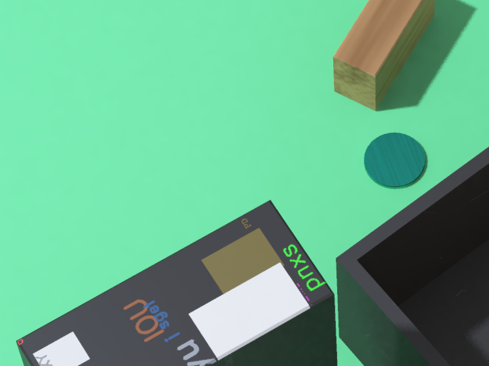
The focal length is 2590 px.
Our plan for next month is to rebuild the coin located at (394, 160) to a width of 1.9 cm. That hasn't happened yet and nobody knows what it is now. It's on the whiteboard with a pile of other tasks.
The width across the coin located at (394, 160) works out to 2.5 cm.
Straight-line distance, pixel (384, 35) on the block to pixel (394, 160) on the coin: 5.1 cm.
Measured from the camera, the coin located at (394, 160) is 105.7 cm away.
